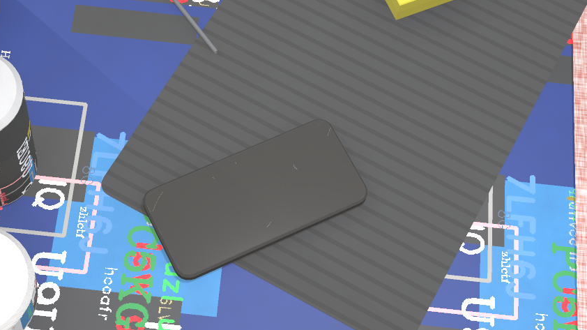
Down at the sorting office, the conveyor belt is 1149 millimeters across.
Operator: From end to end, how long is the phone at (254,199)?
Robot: 153 millimeters
